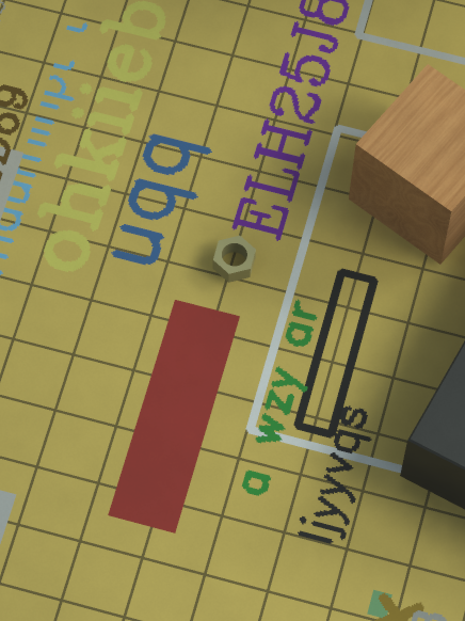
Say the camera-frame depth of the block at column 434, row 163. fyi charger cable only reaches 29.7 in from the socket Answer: roughly 45.7 in
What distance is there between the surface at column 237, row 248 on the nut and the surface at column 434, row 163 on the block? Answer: roughly 3.6 in
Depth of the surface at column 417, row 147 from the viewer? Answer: roughly 45.8 in
